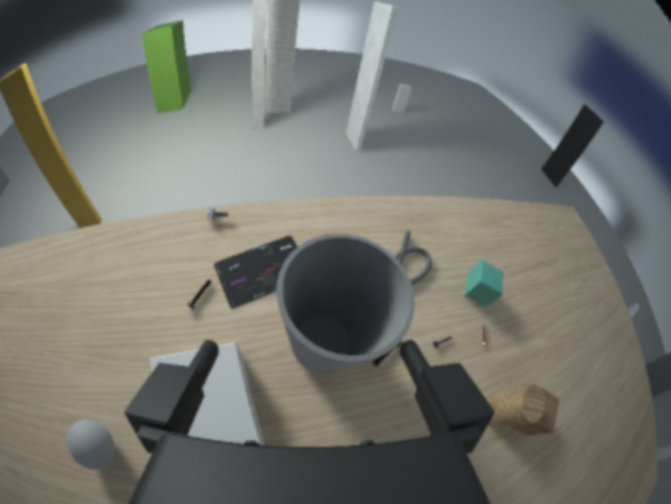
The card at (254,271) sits 25 cm from the camera.
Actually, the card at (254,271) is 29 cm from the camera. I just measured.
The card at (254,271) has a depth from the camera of 29 cm.
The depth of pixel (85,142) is 175 cm.
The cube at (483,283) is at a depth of 29 cm.
